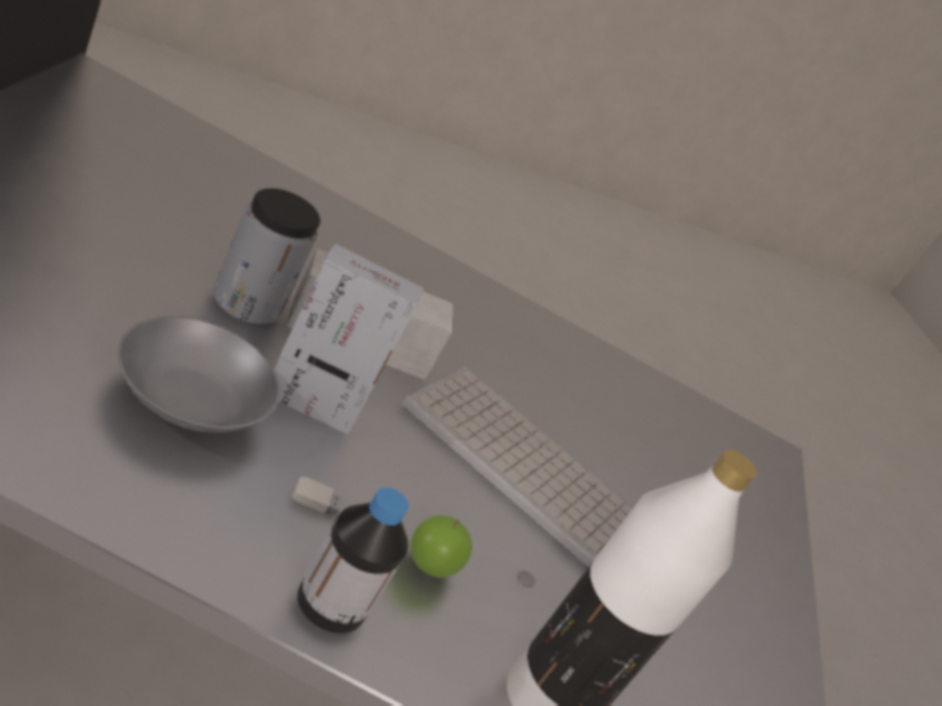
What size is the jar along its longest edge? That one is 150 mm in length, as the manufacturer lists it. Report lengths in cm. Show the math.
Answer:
True size = 15.0 cm (from the question)
So the length is 15.0 cm.
